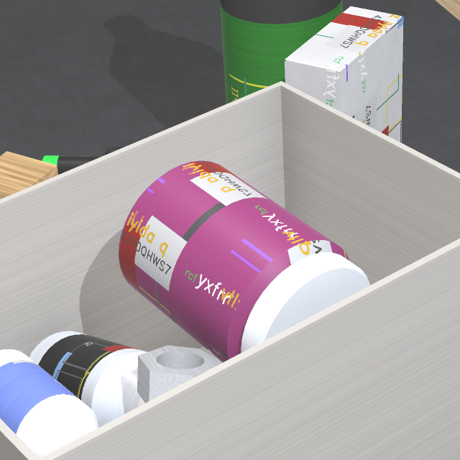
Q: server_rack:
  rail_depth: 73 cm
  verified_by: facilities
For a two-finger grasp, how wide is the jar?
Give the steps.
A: Depth: about 72.6 cm
Edge pixels: (182, 327), (282, 207)
Apparent span = sqrt((282 - 182)^2 + (327 - 207)^2) = 156 px
Focal length: about 1390 px
Actual span = depth * apparent span / focal length = 72.6 * 156 / 1390 = 8.1 cm
